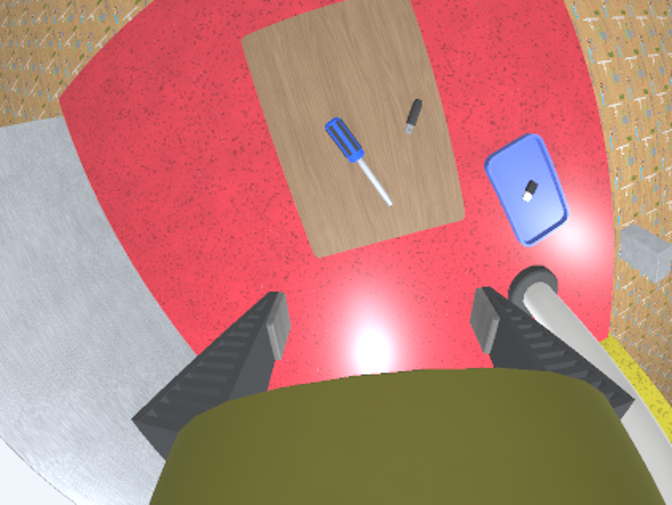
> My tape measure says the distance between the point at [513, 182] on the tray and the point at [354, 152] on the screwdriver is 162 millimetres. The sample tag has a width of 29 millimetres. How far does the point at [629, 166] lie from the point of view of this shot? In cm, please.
Roughly 70.6 cm.
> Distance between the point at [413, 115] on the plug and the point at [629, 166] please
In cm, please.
Roughly 106.2 cm.
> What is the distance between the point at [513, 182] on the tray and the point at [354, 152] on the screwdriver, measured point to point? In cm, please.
16.2 cm.
